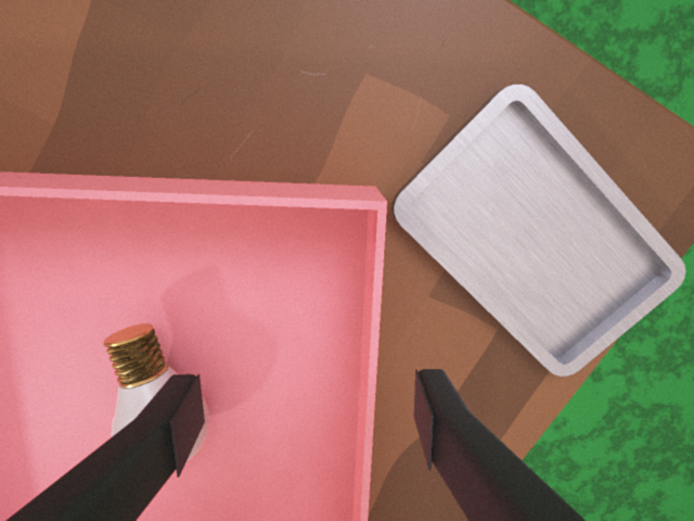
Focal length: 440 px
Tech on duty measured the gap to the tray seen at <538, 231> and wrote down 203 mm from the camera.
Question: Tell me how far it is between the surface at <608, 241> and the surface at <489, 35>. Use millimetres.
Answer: 108 mm.

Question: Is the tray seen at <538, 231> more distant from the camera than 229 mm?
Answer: Nope.

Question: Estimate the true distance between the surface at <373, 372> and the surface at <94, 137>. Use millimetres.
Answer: 159 mm.

